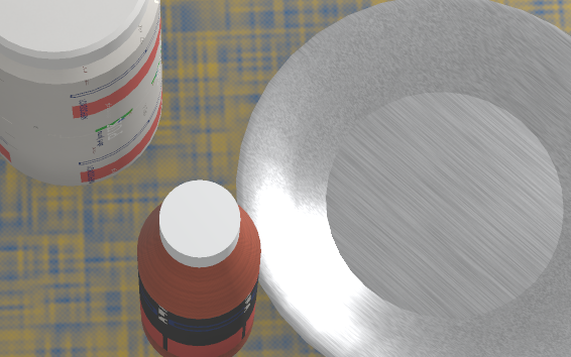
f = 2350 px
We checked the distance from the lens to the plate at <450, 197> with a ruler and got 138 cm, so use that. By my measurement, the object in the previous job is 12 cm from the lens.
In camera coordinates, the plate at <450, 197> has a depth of 138 cm.
